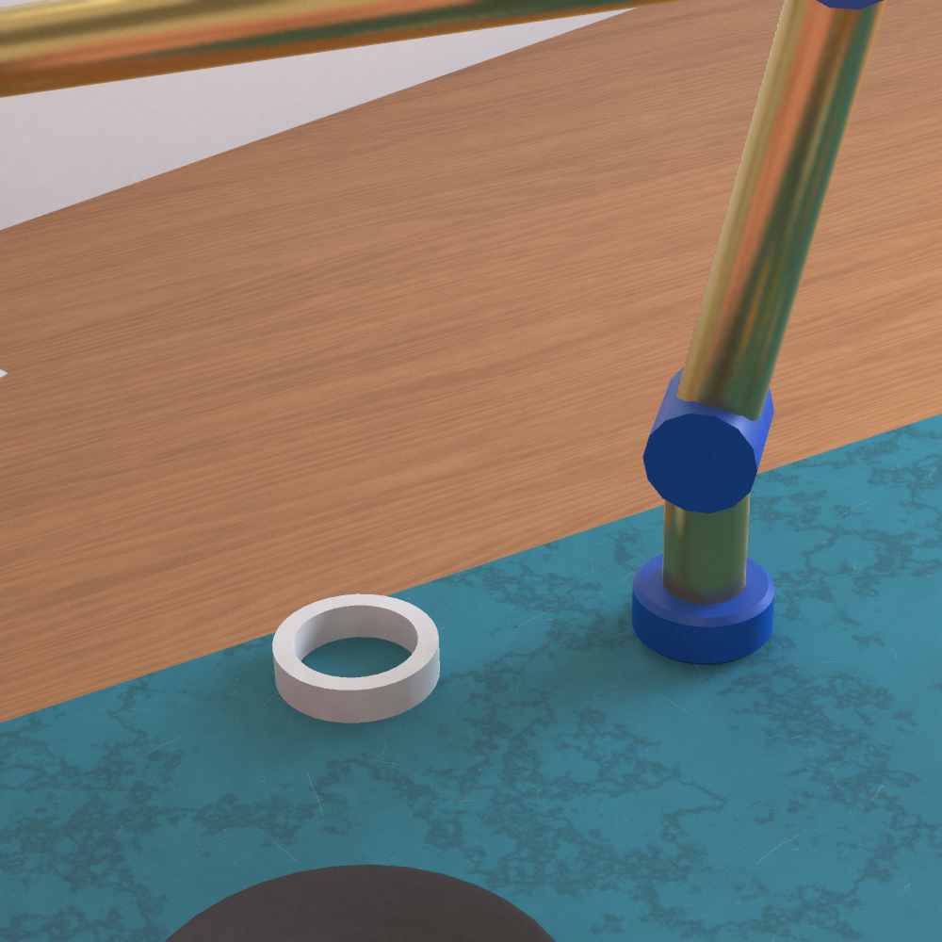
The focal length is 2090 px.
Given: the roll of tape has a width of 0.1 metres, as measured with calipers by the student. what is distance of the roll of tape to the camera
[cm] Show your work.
Real size = 10.0 cm, as given
Endpoints: (274, 662), (438, 654)
Size in pixels = sqrt((438 - 274)^2 + (662 - 654)^2) = 164 px
Distance = focal length * real size / size in pixels = 2090 * 10.0 / 164 = 127.4 cm
